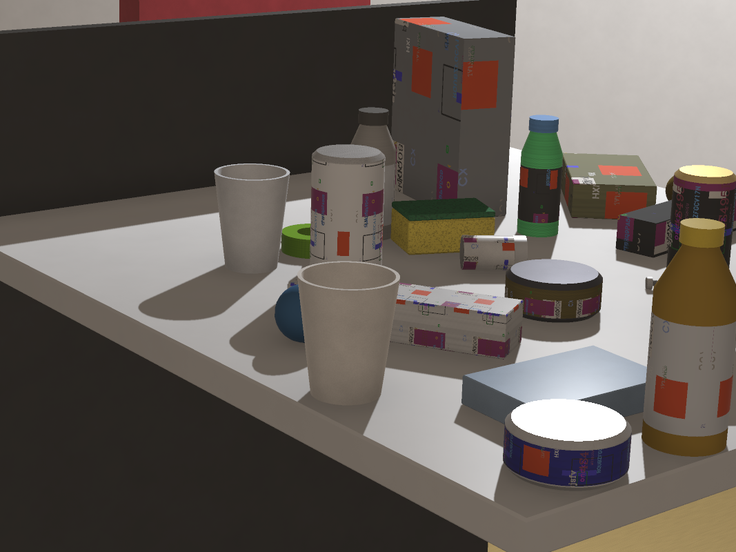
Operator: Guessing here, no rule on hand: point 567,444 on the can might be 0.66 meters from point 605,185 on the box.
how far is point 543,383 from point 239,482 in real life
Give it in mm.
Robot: 856
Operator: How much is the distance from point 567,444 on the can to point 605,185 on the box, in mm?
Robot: 737
